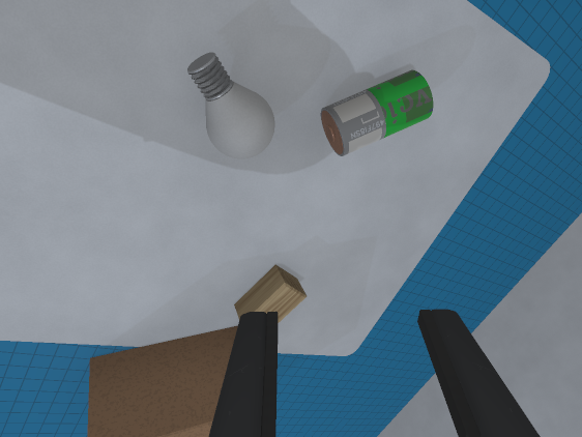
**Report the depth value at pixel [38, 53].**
16.2 centimeters

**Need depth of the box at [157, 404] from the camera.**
23 centimeters

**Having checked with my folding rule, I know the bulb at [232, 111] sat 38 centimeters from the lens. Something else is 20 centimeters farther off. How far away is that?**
58 centimeters

